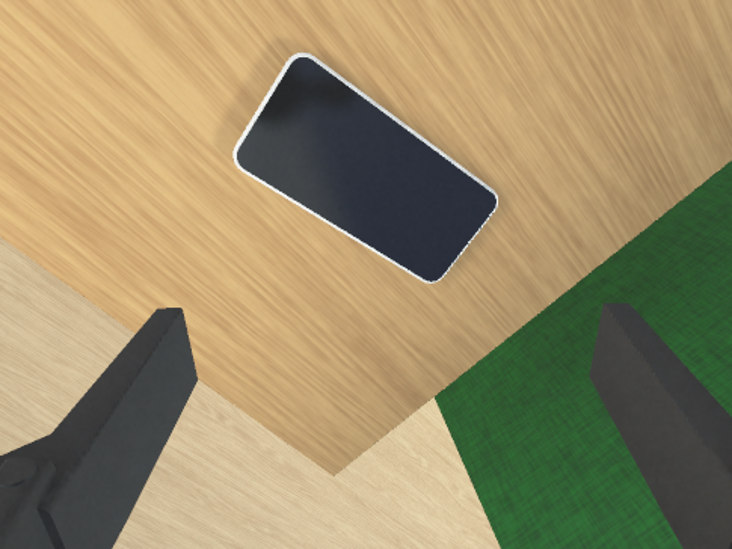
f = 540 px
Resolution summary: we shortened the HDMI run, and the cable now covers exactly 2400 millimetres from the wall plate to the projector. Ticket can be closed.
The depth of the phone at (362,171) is 325 millimetres.
